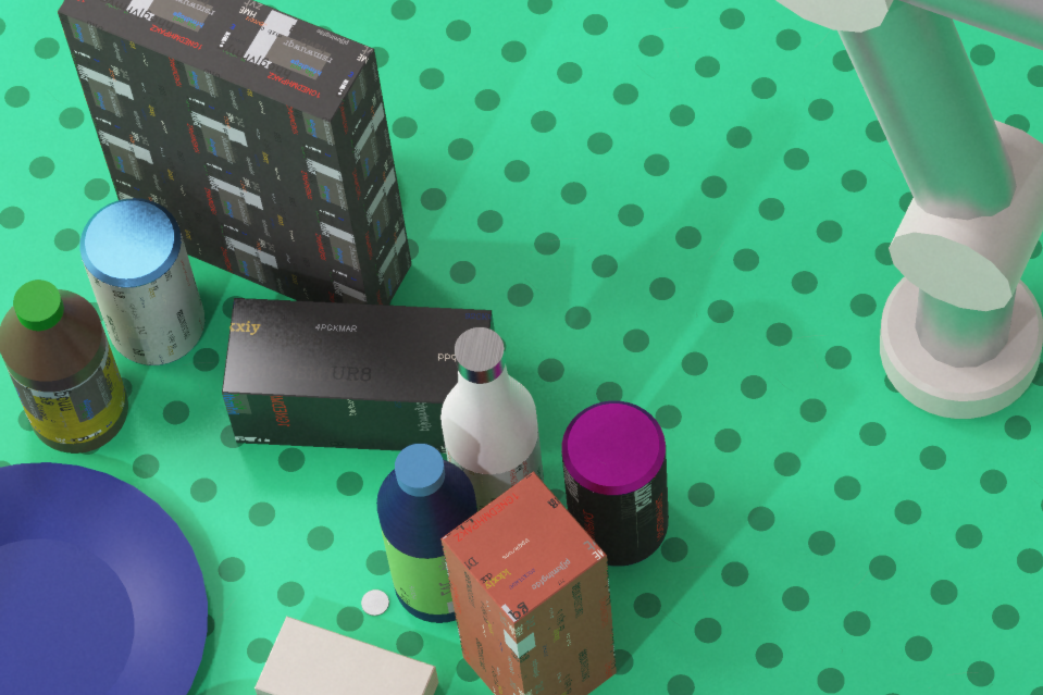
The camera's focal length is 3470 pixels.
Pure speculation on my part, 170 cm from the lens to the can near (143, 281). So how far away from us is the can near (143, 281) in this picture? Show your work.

Real span: about 6.5 cm
Endpoints: (95, 298), (190, 265)
Span in pixels = sqrt((190 - 95)^2 + (298 - 265)^2) = 101 px
Distance = focal length * real span / span in pixels = 3470 * 6.5 / 101 = 223.3 cm
